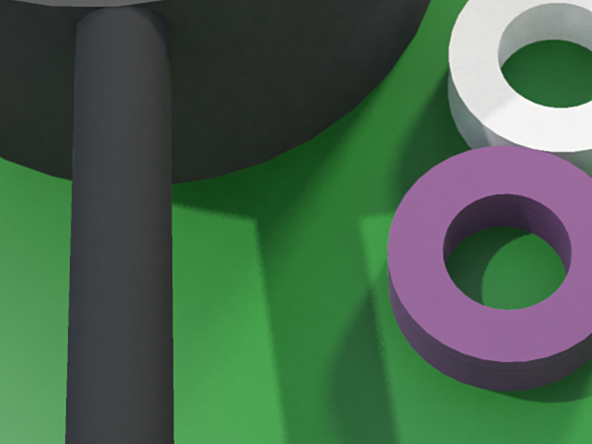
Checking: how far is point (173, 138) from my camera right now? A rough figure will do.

approximately 57 cm

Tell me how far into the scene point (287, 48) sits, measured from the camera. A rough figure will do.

approximately 55 cm

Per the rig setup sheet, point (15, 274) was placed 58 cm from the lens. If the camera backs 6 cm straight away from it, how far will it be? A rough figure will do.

64 cm

